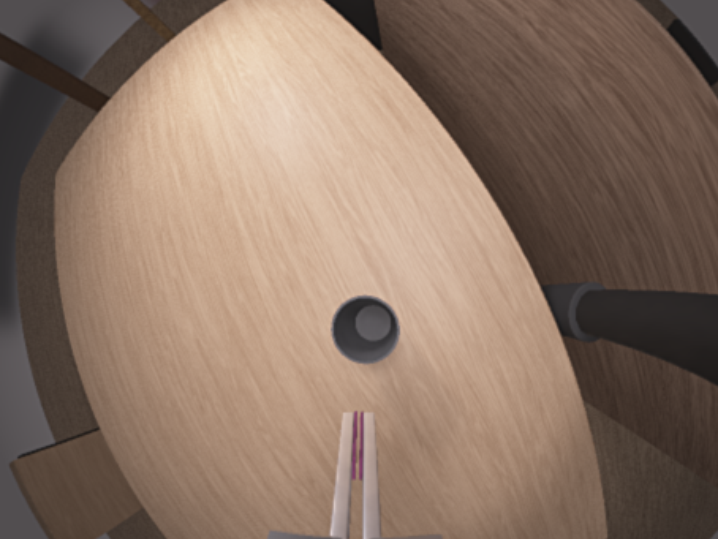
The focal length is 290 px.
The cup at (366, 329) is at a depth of 39.8 cm.
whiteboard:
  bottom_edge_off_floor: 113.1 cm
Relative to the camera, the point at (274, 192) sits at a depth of 44.4 cm.
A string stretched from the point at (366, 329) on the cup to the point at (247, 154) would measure 35.8 cm.
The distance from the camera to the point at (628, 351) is 49.6 cm.
